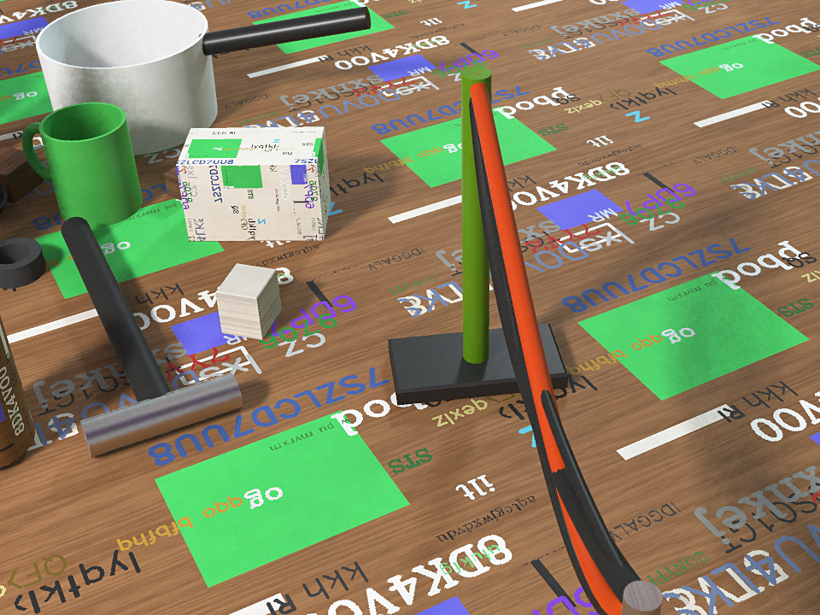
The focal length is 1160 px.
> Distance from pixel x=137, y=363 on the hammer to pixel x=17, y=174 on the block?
32.8 cm
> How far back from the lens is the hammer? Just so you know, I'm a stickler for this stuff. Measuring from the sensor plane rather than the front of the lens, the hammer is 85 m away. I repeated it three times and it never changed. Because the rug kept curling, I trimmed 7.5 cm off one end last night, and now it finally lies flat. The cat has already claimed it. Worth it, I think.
I think there's been a mix-up: it looks like 85 cm, not 85 m.
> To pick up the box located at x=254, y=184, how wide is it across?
12.9 cm
